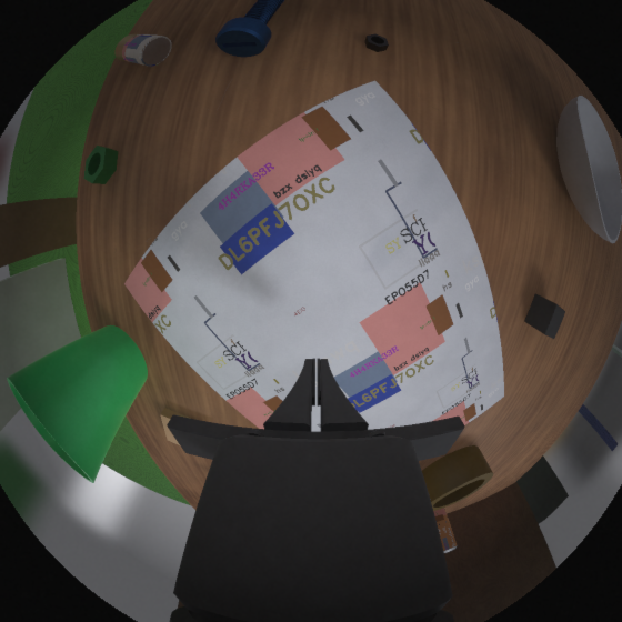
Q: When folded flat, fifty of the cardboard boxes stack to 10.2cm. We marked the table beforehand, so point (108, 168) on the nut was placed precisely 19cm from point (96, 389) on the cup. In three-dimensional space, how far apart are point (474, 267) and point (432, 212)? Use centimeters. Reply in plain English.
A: Straight line: 6.3 cm.
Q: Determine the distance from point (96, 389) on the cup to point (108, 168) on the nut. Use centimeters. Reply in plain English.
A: Straight line: 19 cm.
